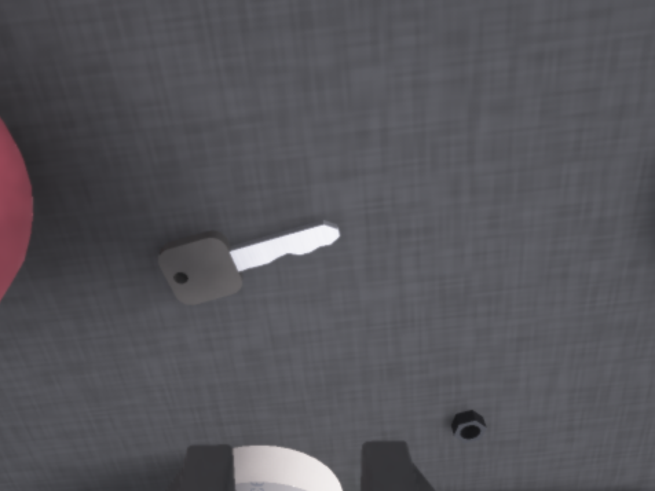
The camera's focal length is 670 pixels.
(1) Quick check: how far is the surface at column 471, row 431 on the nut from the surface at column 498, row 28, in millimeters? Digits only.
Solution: 133
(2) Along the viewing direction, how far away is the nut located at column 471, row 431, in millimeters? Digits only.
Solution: 227
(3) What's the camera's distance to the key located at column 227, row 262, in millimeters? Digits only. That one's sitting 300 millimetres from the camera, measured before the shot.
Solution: 300
